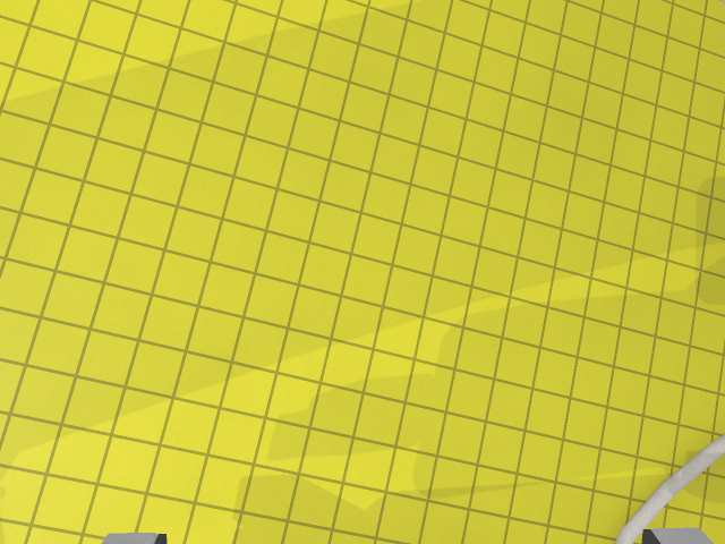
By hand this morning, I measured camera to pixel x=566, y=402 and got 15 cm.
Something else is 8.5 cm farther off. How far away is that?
23.5 cm

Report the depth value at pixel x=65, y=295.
About 13 cm

